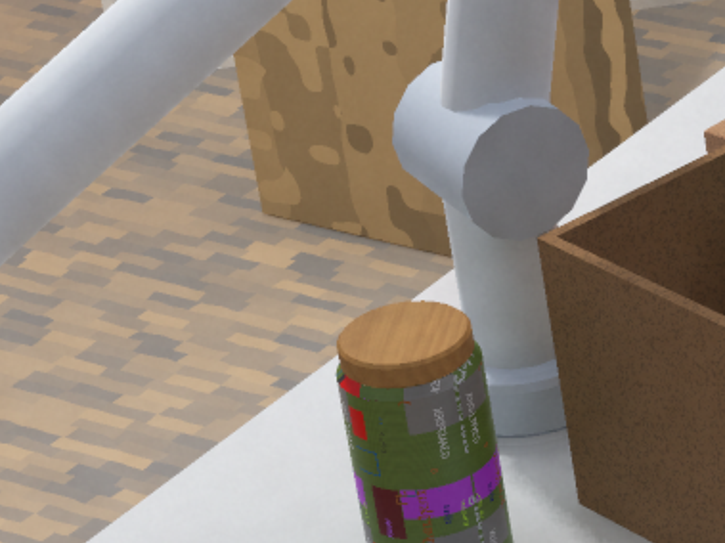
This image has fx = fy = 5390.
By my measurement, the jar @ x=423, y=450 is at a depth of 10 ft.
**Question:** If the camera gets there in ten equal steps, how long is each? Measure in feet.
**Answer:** 1 ft.

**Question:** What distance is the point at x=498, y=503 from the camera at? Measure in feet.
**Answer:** 10 ft.

